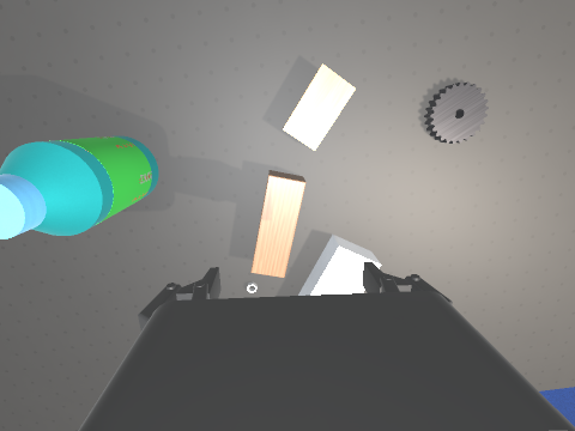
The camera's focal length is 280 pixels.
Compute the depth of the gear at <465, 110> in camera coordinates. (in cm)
~23.5 cm.

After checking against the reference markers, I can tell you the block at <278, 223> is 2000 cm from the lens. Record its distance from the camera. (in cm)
2000 cm can't be right. It looks like about 24.1 cm.

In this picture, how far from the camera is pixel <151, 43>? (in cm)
~21.9 cm.

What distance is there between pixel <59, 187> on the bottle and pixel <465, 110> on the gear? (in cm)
~29.6 cm.

